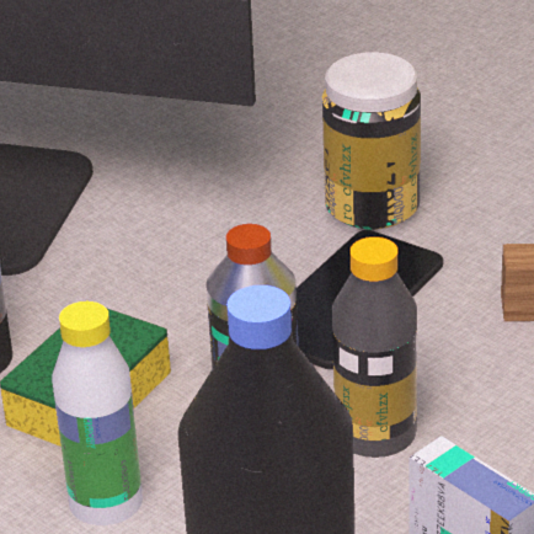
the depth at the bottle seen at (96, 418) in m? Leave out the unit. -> 1.24
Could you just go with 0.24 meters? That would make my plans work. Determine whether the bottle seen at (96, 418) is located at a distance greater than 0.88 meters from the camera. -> yes
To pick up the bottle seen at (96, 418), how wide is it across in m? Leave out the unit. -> 0.05
